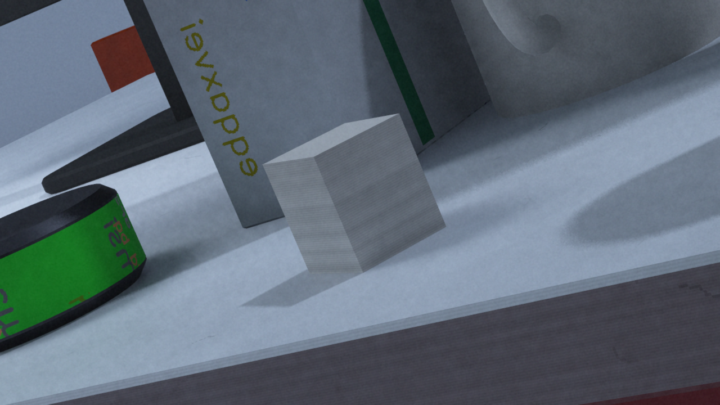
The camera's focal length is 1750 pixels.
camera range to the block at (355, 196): 48.3cm
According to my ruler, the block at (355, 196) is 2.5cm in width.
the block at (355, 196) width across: 2.5cm
